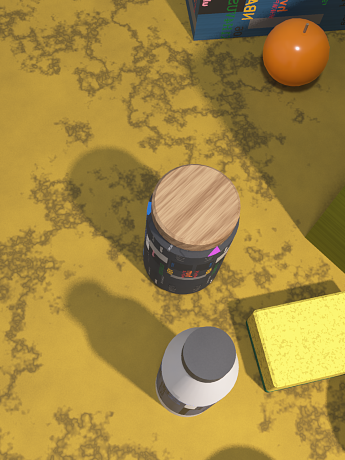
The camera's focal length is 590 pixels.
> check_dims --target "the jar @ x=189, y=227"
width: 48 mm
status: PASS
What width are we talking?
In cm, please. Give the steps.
Real size = 4.8 cm, as given
There's nothing to calculate: the width is 4.8 cm.
